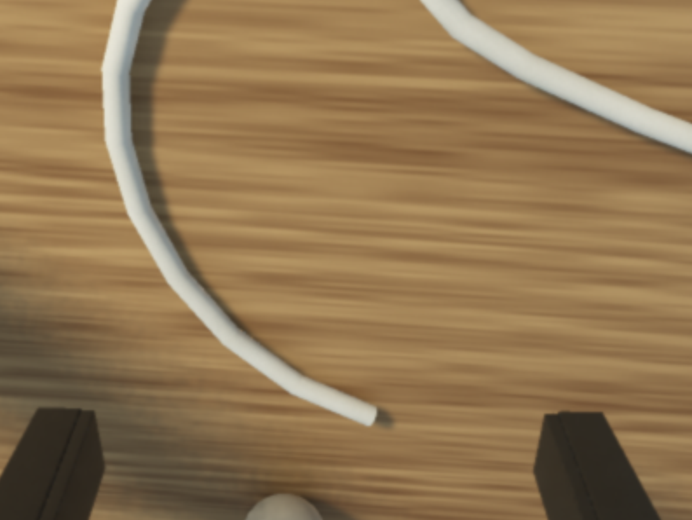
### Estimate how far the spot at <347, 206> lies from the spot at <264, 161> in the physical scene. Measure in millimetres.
26

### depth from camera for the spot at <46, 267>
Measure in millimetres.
227

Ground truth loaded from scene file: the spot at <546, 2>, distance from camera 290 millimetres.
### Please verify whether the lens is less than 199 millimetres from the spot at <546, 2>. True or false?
False.

